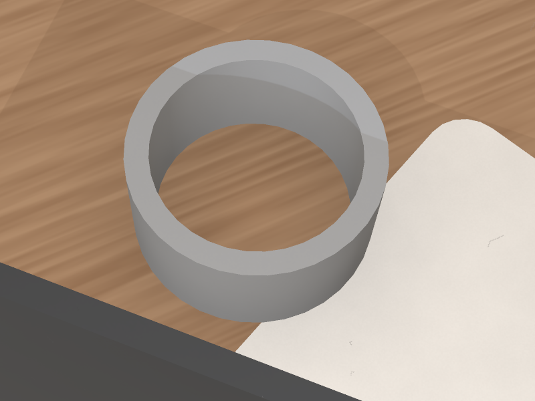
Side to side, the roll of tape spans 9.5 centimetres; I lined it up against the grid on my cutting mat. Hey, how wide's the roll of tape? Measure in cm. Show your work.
Real size ≈ 9.5 cm, as given
There's nothing to calculate: the width is 9.5 cm.
